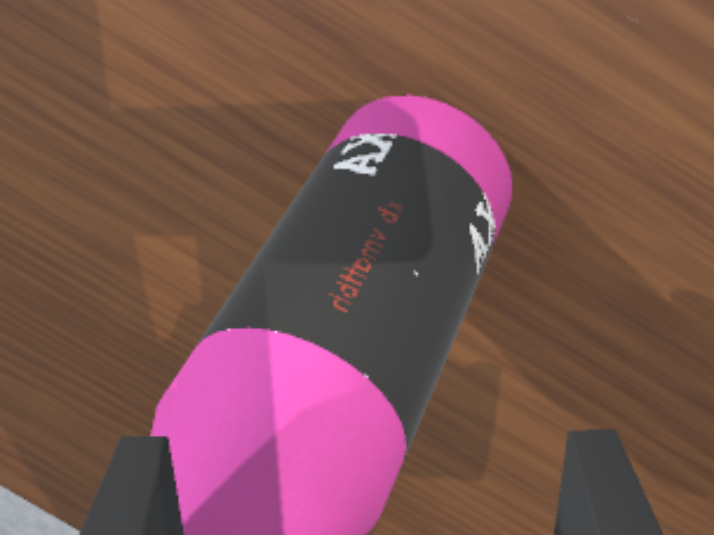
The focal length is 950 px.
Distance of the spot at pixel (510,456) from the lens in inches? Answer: Approximately 11.1 in.
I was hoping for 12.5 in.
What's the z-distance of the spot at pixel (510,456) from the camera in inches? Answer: Depth: 11.1 in.
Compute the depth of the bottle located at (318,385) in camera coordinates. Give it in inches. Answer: I'd estimate 6 in.
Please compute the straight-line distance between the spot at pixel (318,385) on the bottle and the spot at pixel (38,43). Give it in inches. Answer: About 5.4 in apart.
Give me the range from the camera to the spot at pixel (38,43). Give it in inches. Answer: Close to 9.4 in.
